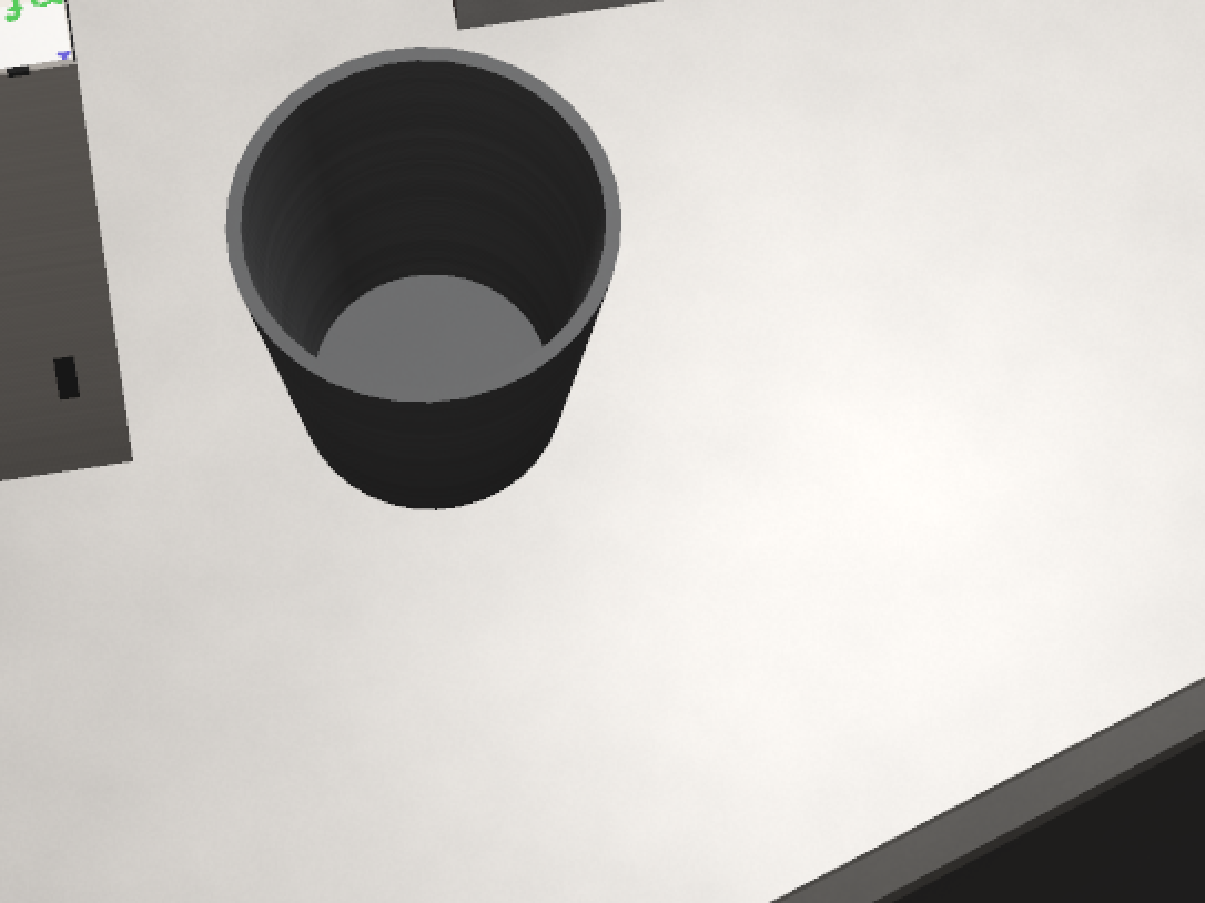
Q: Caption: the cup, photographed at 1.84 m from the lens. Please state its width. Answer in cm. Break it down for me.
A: Distance from the camera = 184.0 cm (your figure)
Endpoints: (228, 202), (589, 335)
Span in pixels = √((589 − 228)² + (335 − 202)²) = 385 px
Focal length ≈ 7160 px
True span = distance from the camera × span in pixels ÷ focal length = 184.0 × 385 ÷ 7160 = 9.9 cm
